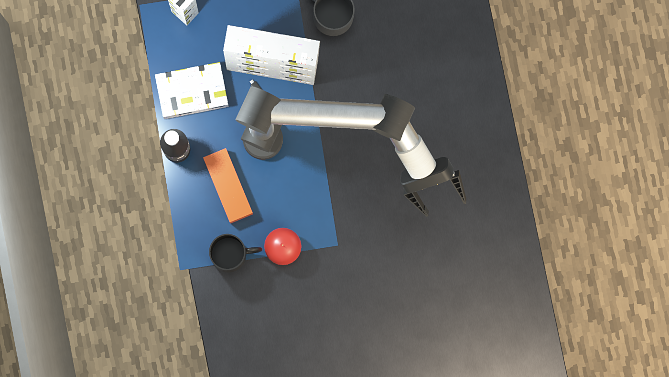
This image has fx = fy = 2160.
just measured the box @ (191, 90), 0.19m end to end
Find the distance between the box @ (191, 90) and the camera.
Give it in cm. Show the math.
True size = 19.0 cm (from the question)
Opposite edges: (159, 96), (223, 84)
Size in pixels = sqrt((223 - 159)^2 + (96 - 84)^2) = 65 px
Distance from the camera = focal length * true size / size in pixels = 2160 * 19.0 / 65 = 631.4 cm
